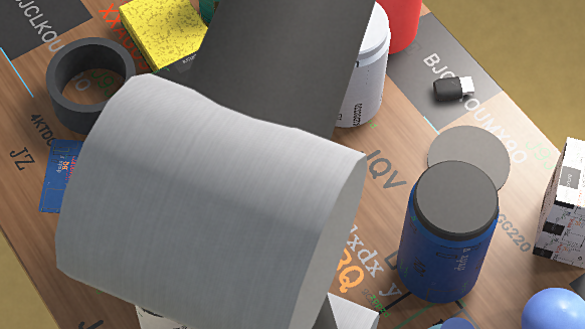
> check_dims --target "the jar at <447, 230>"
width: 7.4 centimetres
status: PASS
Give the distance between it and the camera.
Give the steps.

Real span ≈ 7.4 cm (from the question)
Edge pixels: (404, 221), (490, 242)
Apparent span = √((490 - 404)² + (242 - 221)²) = 89 px
Focal length ≈ 1210 px
Distance = focal length · real span / apparent span = 1210 · 7.4 / 89 = 100.6 cm
